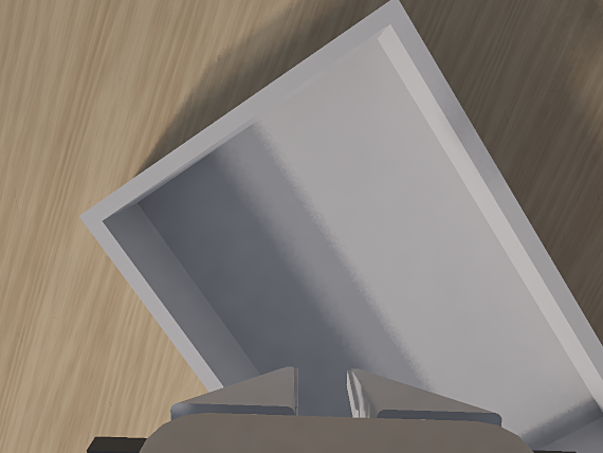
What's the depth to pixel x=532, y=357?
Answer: 27 centimetres
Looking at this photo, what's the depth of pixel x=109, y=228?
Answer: 22 centimetres
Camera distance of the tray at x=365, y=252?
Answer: 26 centimetres
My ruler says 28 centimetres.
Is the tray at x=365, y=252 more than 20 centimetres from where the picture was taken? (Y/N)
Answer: Y
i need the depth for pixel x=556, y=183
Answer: 27 centimetres
